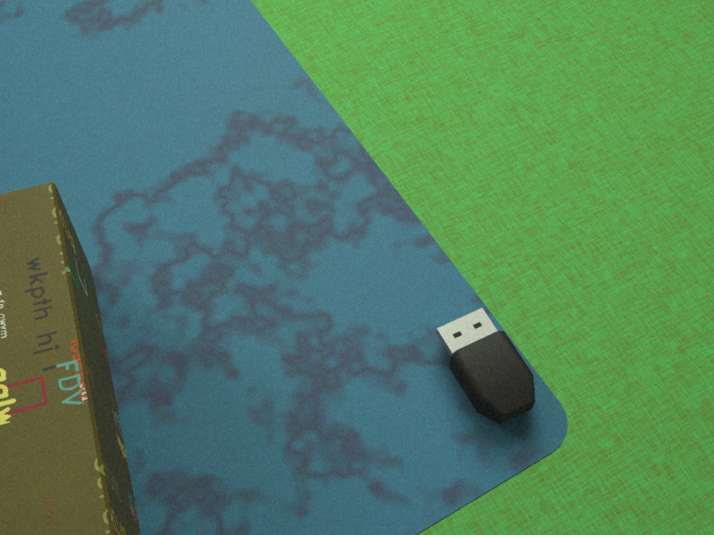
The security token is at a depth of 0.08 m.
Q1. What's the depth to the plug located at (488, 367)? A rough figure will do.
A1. Roughly 0.25 m.

